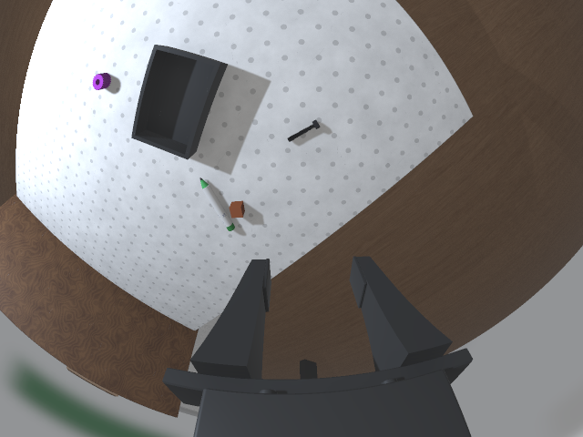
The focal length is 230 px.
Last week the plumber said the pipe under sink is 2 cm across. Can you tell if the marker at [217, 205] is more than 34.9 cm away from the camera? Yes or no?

yes

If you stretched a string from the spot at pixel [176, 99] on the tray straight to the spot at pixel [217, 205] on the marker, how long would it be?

Approximately 20.3 cm.

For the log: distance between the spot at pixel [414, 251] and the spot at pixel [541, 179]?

It's about 142.7 cm.

